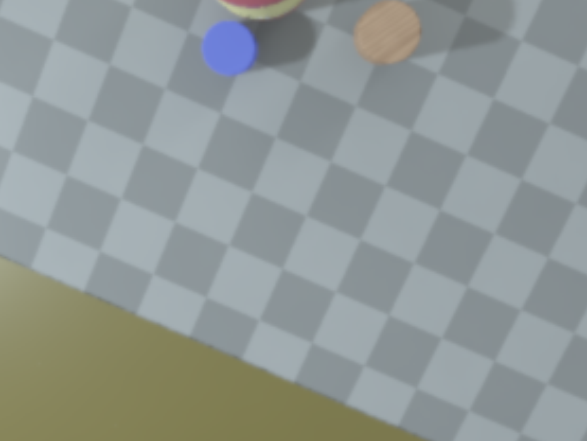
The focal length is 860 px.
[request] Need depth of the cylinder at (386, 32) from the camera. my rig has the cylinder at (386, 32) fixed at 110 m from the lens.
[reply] I think there's been a mix-up: it looks like 0.489 m, not 110 m.
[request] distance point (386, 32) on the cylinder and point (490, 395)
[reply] 0.252 m
